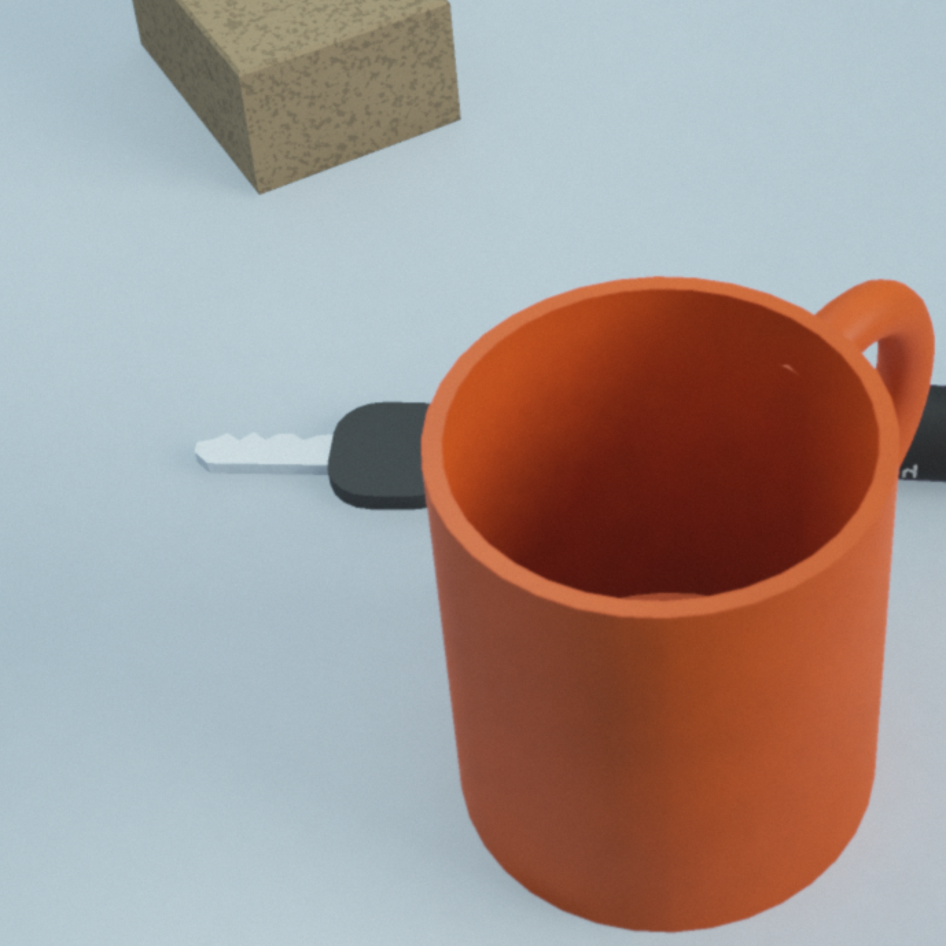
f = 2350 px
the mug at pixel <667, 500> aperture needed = 2.6 inches.
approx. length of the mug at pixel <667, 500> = 4.1 inches.
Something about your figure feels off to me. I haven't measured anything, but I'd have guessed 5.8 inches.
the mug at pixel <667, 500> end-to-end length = 4.1 inches.
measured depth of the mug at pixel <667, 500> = 15.9 inches.
